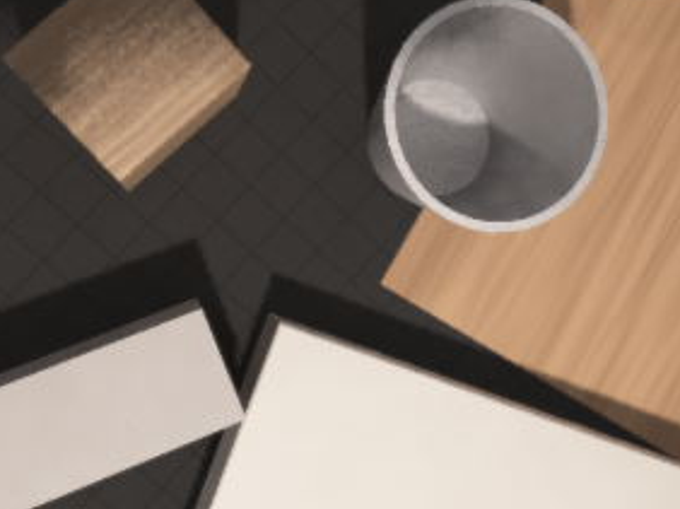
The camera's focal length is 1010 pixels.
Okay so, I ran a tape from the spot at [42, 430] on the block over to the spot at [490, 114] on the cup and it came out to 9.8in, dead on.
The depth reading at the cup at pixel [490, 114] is 19.2in.
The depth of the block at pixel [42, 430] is 15.8in.
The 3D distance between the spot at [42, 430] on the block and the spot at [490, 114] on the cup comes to 9.8in.
